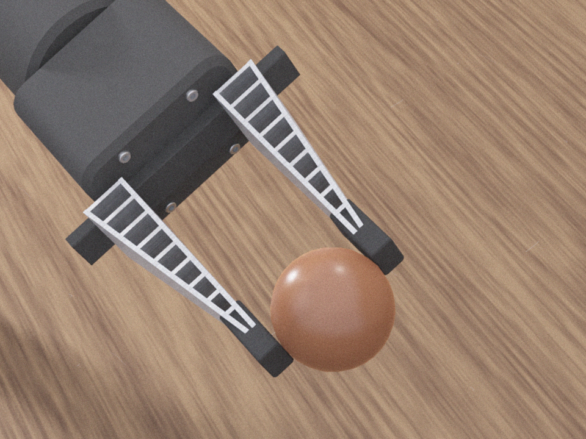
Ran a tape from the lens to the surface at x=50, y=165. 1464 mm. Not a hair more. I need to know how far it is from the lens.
1464 mm
